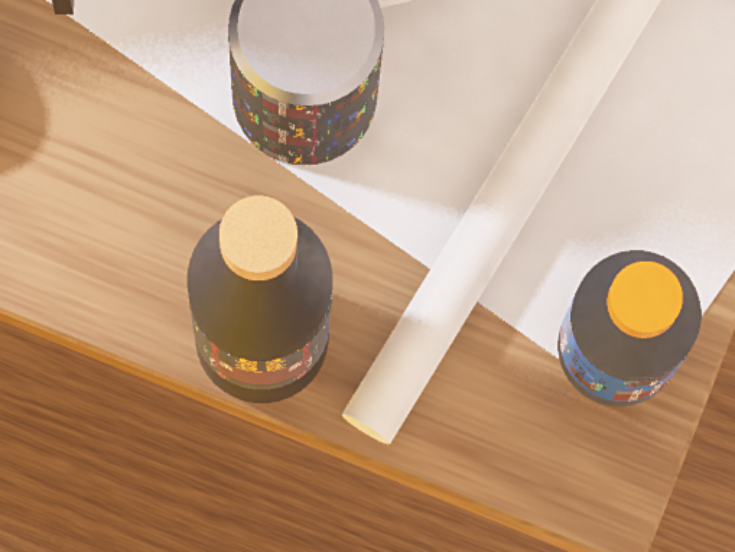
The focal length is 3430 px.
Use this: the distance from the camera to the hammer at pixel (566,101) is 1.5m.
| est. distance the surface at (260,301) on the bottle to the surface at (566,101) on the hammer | 0.2m |
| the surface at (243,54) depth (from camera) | 1.4m |
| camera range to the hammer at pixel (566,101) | 1.5m |
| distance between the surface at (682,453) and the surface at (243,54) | 0.3m |
